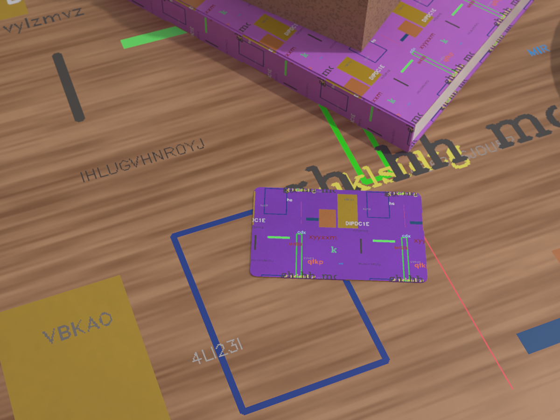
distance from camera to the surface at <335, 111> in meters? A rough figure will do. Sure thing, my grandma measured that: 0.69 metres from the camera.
0.69 metres.

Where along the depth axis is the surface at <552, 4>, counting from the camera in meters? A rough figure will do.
About 0.77 metres.

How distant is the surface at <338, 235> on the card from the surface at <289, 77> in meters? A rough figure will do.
About 0.14 metres.

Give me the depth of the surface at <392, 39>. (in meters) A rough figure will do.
About 0.7 metres.

